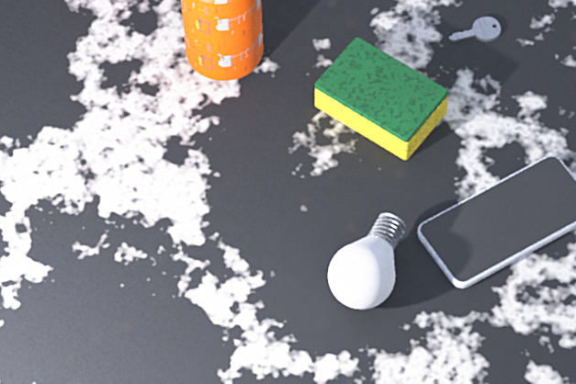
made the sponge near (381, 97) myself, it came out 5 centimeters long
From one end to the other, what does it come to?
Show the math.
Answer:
Real size = 5.0 cm, as given
So the length is 5.0 cm.
